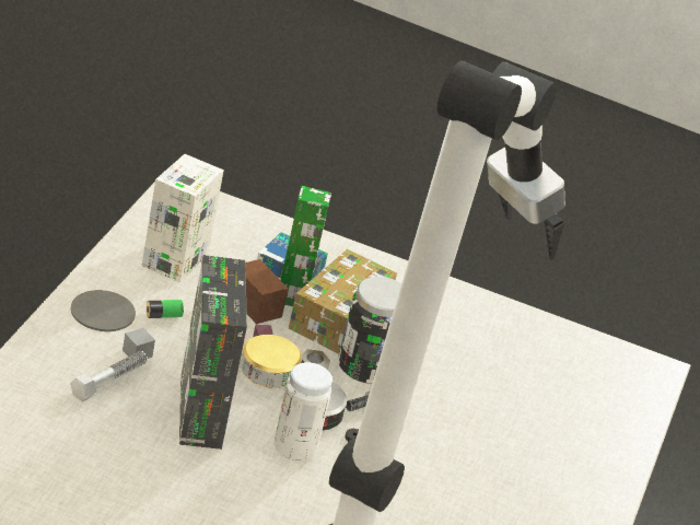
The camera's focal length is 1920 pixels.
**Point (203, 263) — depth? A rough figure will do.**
255cm

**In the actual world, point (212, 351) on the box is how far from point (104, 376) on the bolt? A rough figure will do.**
21cm

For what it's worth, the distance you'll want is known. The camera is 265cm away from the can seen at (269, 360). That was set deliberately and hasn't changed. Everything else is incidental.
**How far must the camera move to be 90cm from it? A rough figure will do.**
175cm

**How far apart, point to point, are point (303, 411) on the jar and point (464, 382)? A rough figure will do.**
35cm

